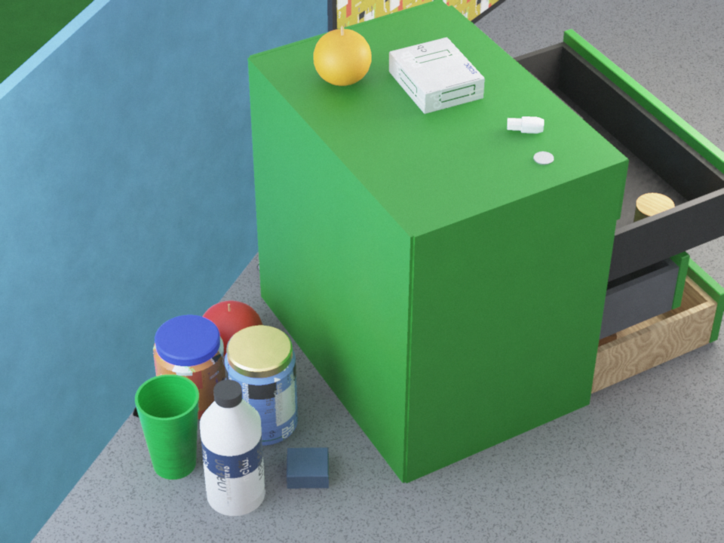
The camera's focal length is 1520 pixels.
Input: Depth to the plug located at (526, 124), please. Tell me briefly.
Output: Looks like 1.6 m.
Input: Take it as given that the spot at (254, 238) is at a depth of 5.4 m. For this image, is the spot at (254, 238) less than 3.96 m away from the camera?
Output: No
